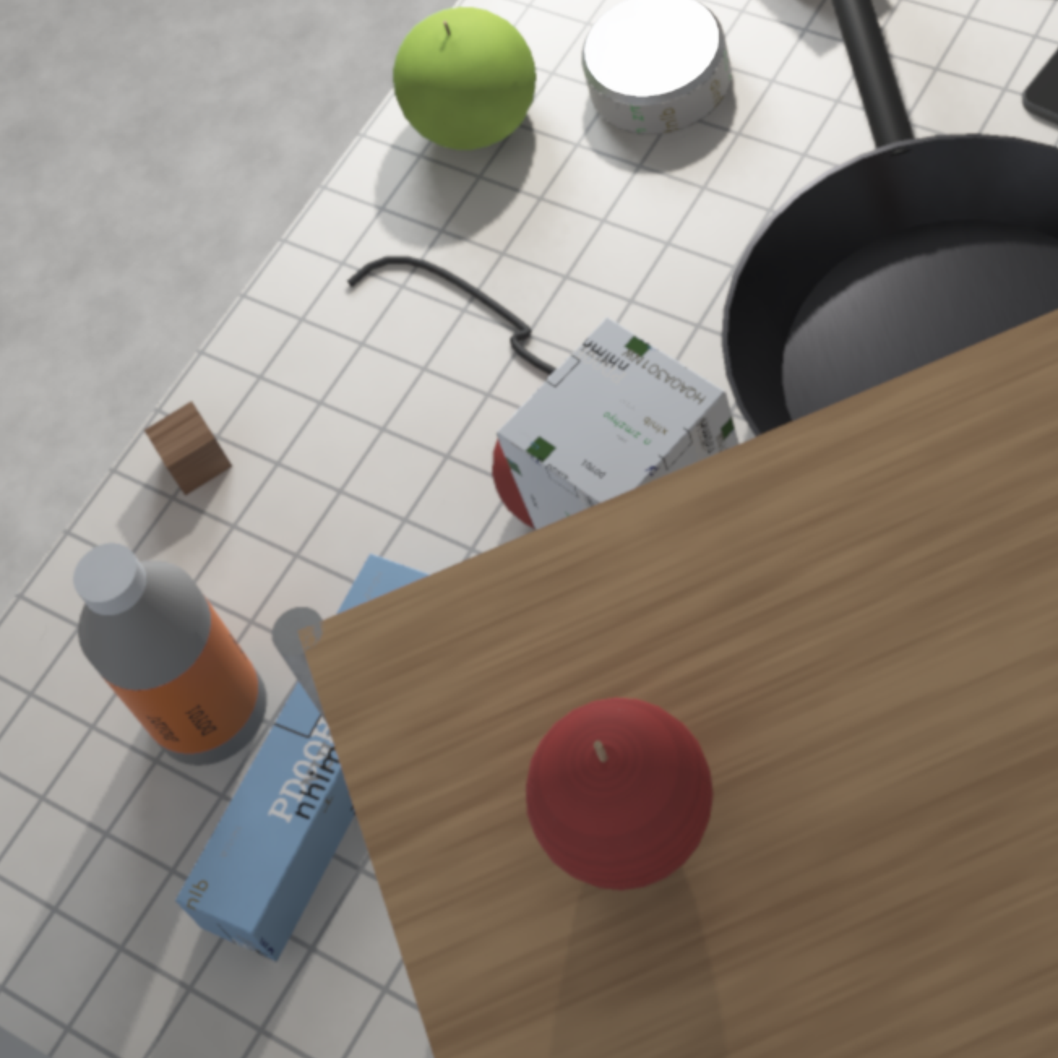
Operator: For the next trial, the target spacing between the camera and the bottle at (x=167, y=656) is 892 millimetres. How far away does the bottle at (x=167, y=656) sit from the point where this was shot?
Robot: 1008 millimetres.
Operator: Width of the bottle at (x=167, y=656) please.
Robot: 58 millimetres.
